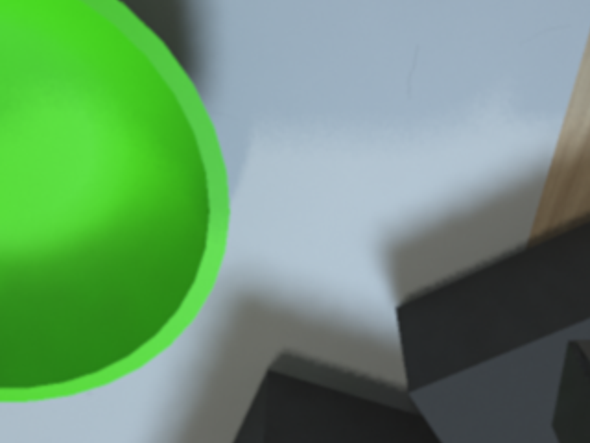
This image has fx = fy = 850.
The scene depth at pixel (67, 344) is 5.8 inches.
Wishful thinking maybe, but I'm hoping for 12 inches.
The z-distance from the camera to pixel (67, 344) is 5.8 inches.
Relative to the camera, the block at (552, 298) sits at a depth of 5.6 inches.
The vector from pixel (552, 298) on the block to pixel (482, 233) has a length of 0.7 inches.
